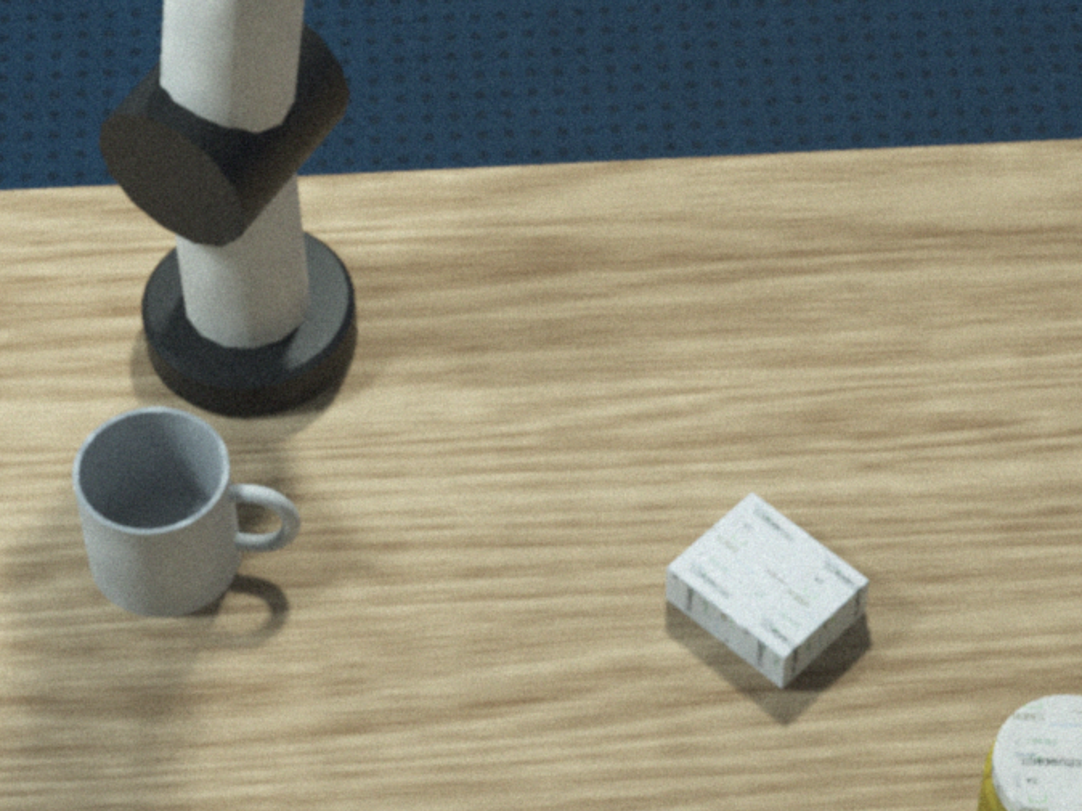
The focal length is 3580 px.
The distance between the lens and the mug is 6.5 ft.
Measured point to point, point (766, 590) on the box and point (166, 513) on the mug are 1.1 ft apart.
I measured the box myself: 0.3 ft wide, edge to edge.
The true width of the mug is 0.3 ft.
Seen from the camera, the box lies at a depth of 6.4 ft.
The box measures 0.3 ft across.
